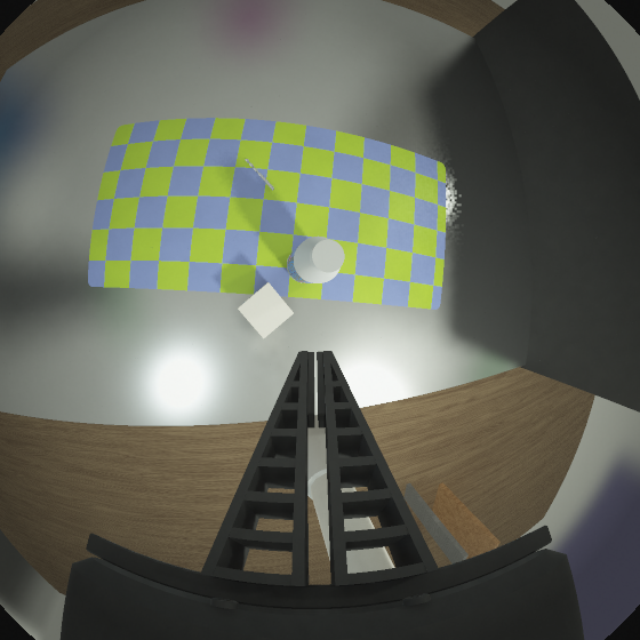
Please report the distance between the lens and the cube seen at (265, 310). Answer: Approximately 31.5 centimetres
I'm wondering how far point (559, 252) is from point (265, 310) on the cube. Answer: Approximately 59.2 centimetres
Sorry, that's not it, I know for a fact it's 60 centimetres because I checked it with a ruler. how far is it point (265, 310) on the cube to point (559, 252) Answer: 60 centimetres
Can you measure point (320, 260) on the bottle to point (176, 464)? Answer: Approximately 160.8 centimetres
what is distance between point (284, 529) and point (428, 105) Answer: Approximately 226.2 centimetres
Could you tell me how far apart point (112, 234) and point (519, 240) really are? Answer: Approximately 77.4 centimetres
